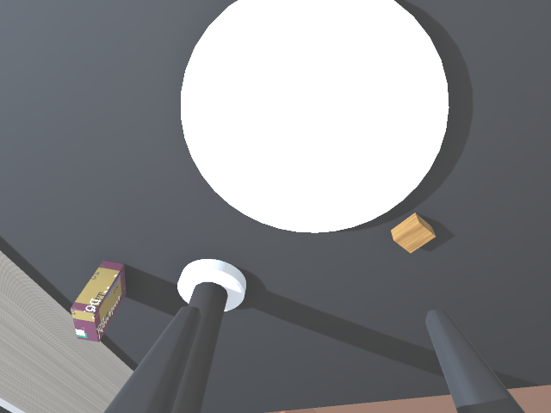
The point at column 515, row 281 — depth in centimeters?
43
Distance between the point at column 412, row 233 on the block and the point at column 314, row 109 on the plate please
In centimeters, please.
18.1
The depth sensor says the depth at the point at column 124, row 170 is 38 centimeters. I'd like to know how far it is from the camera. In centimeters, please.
38
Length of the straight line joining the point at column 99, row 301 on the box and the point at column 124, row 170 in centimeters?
16.4
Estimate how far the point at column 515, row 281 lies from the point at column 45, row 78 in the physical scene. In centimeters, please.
58.7
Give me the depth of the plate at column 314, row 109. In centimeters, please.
31.3
